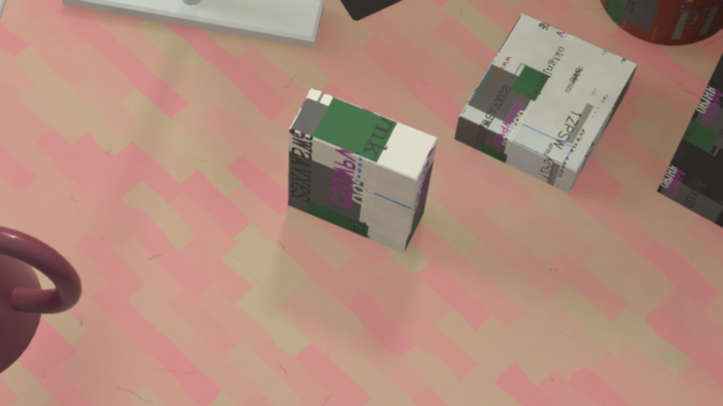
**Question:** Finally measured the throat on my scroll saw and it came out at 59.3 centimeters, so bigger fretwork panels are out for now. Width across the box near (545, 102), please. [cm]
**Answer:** 7.5

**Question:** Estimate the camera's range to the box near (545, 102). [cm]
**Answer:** 92.4

